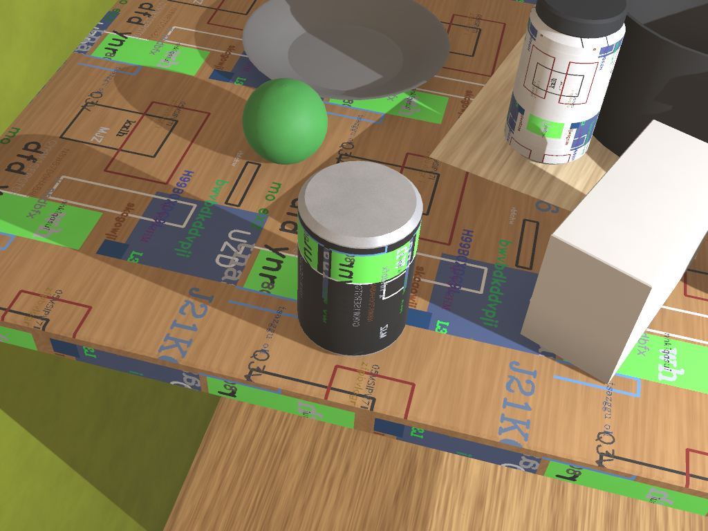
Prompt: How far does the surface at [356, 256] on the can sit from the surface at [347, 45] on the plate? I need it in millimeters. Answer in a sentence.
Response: The surface at [347, 45] on the plate and the surface at [356, 256] on the can are 371 millimeters apart.

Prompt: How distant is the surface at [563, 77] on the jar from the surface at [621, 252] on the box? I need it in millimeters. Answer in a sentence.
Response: The straight-line distance between the surface at [621, 252] on the box and the surface at [563, 77] on the jar is 187 millimeters.

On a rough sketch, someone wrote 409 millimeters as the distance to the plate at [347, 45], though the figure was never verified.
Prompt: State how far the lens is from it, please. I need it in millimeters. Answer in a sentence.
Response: Relative to the camera, the plate at [347, 45] sits at a depth of 801 millimeters.

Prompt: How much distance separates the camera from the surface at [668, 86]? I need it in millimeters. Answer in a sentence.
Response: The camera is separated from the surface at [668, 86] by 647 millimeters.

